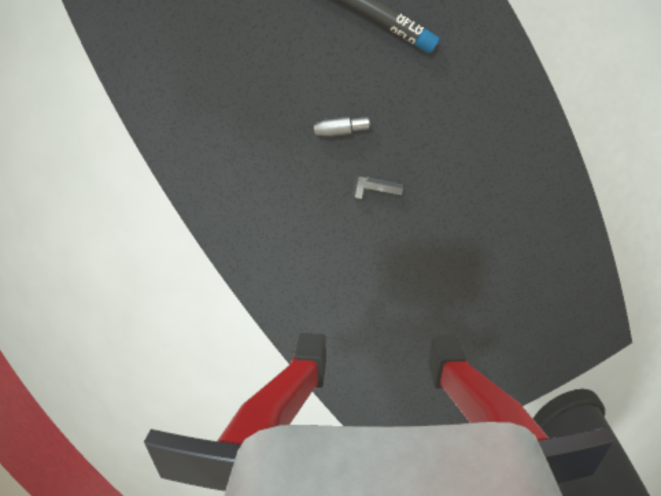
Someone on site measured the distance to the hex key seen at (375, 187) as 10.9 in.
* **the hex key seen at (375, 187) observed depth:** 10.9 in
